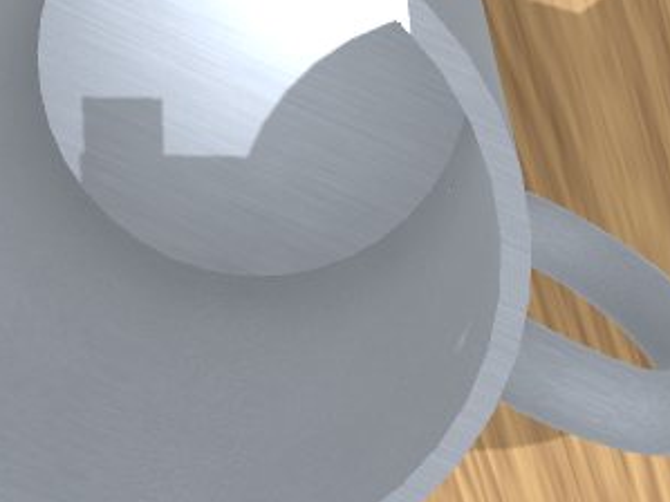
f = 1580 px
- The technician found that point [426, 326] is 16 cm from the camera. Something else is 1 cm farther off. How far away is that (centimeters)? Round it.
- 17 cm
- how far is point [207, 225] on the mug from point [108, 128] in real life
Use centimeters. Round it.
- 2 cm
